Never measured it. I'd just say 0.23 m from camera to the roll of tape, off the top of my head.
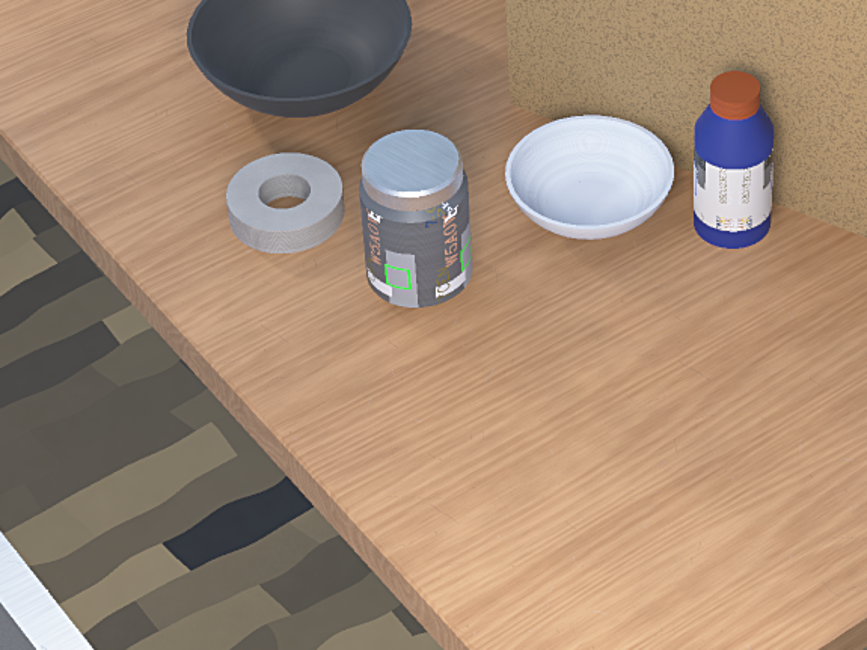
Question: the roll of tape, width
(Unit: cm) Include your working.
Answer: Depth ≈ 176.3 cm
Opposite edges: (226, 202), (343, 202)
Size in the image = 343 − 226 = 117 px
Focal length ≈ 2880 px
Actual size = depth × size in the image ÷ focal length = 176.3 × 117 ÷ 2880 = 7.2 cm
